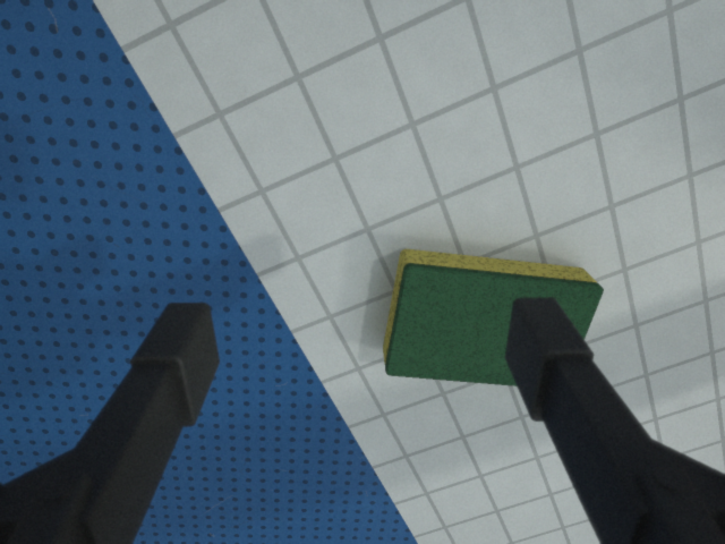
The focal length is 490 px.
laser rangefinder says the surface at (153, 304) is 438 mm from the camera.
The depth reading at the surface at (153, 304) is 438 mm.
